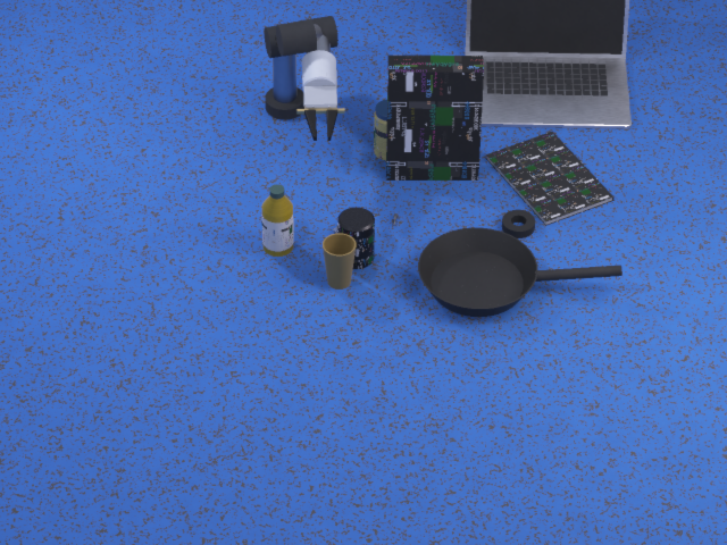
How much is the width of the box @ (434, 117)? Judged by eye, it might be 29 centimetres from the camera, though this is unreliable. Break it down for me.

Depth ≈ 513.1 cm
Edge pixels: (387, 118), (481, 118)
Size in pixels = 481 - 387 = 94 px
Focal length ≈ 2500 px
True size = depth · size in pixels / focal length = 513.1 · 94 / 2500 = 19.3 cm
